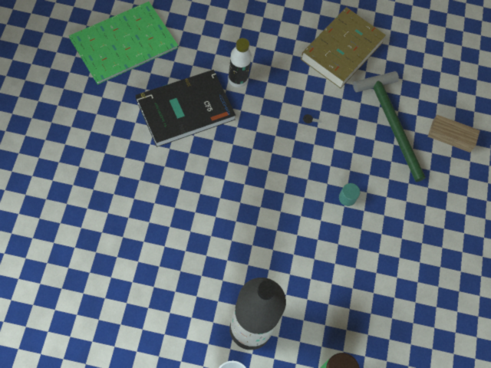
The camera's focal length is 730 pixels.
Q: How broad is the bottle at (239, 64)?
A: 0.04m
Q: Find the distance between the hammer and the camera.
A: 1.76m
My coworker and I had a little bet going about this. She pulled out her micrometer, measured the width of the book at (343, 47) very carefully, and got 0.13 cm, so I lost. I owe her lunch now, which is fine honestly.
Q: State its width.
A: I think there's been a mix-up: it looks like 0.13m, not 0.13 cm.
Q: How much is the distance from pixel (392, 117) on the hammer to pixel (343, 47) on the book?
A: 0.22m
